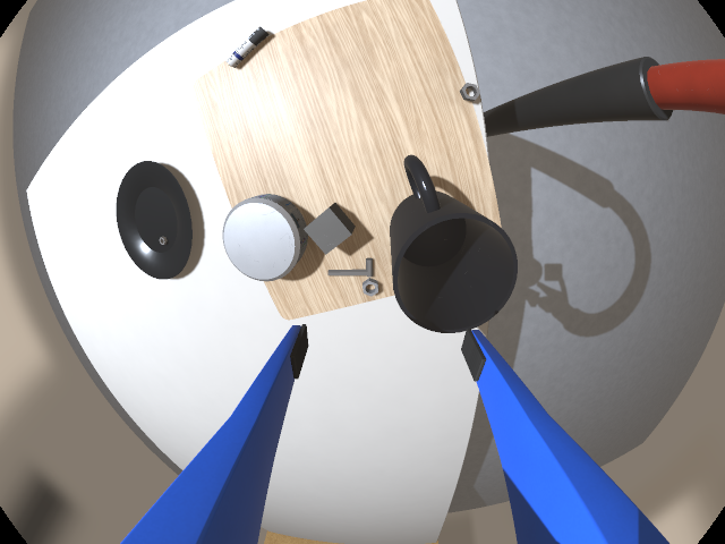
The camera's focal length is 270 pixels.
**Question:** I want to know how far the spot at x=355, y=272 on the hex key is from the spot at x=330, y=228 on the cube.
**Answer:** ~6.1 cm.

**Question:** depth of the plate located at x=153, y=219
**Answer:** ~27.2 cm.

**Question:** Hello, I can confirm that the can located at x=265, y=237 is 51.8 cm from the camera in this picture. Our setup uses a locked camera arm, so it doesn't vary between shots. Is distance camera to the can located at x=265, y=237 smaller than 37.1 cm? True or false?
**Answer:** False.

